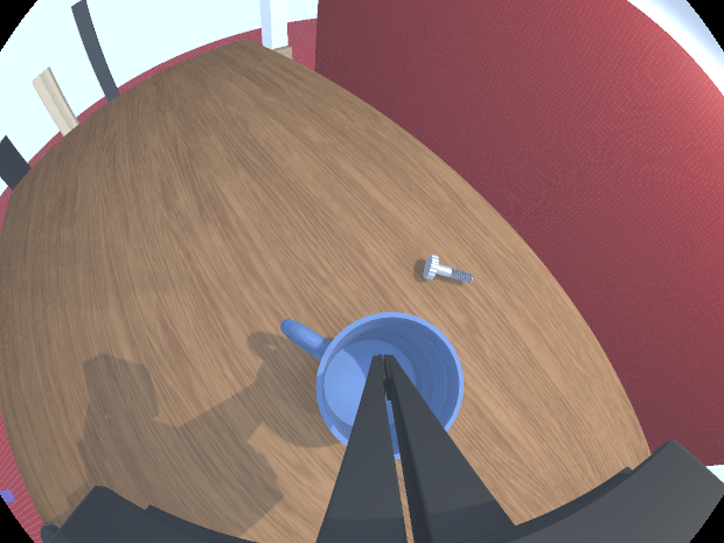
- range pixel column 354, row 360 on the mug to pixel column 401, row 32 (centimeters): 68.6
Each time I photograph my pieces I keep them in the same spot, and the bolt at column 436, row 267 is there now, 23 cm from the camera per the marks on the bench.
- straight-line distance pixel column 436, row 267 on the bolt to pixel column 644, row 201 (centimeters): 43.9
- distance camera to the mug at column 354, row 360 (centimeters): 20.7
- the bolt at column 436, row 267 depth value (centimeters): 23
